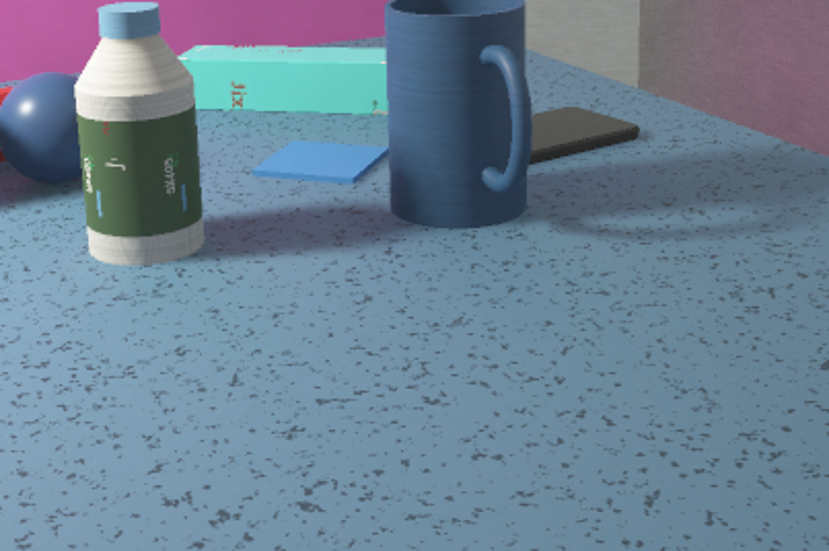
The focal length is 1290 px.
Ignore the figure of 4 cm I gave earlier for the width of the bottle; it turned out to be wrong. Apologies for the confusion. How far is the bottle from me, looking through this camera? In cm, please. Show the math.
Actual span ≈ 5.7 cm
Edge pixels: (78, 138), (195, 128)
Span in the image = √((195 − 78)² + (138 − 128)²) = 117 px
Distance = focal length × actual span / span in the image = 1290 × 5.7 / 117 = 62.8 cm
